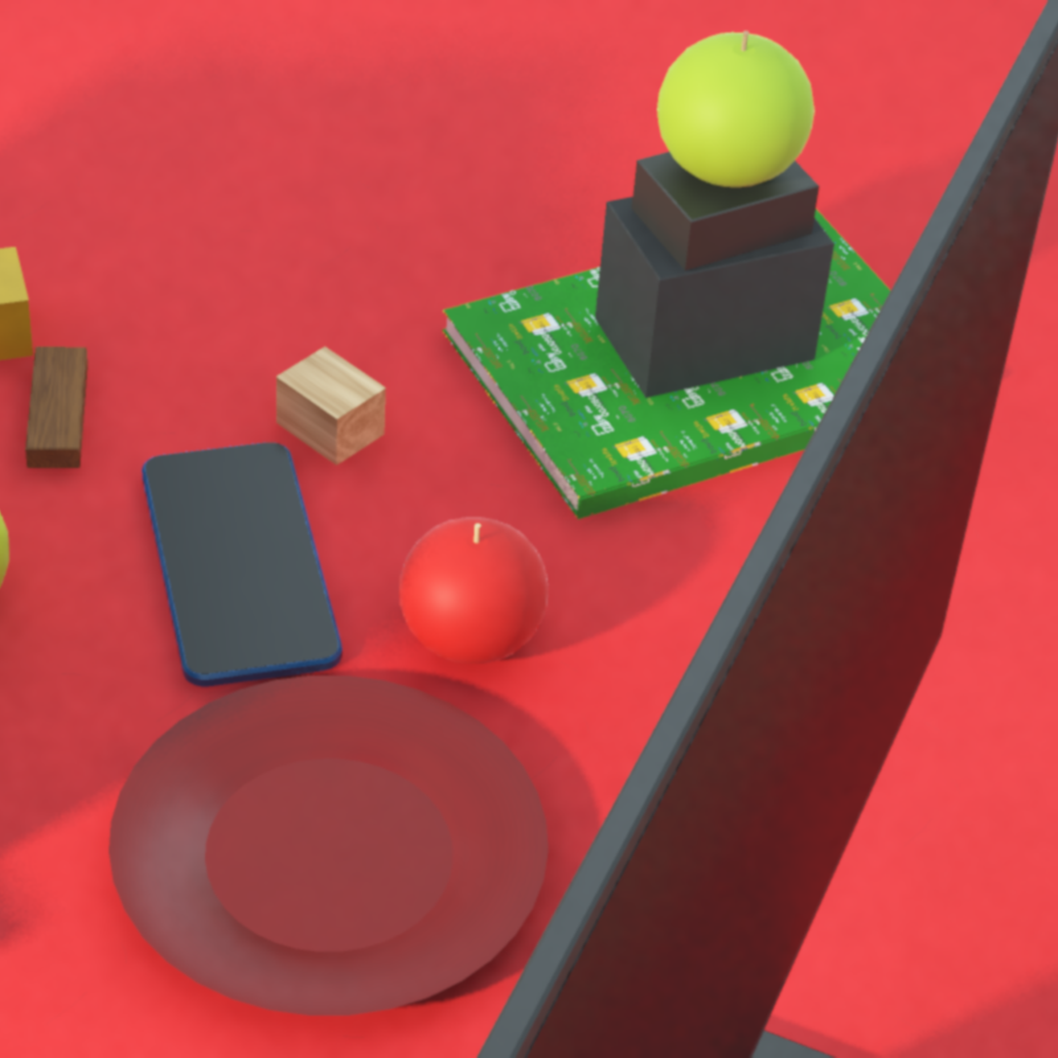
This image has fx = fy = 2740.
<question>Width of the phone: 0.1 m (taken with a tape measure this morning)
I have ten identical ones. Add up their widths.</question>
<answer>1 m.</answer>
